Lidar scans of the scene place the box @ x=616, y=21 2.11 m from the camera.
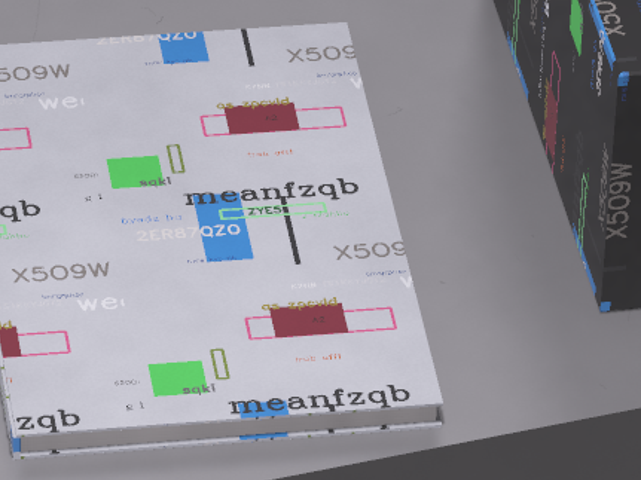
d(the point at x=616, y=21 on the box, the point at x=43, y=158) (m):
0.21
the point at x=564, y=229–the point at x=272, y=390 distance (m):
0.14
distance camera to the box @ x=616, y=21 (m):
2.11
